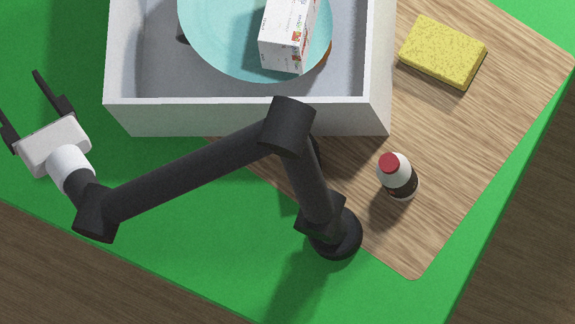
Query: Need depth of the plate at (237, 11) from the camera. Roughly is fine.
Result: about 4.7m
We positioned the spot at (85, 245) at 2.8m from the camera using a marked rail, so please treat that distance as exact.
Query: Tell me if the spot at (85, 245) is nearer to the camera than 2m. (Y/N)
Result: N
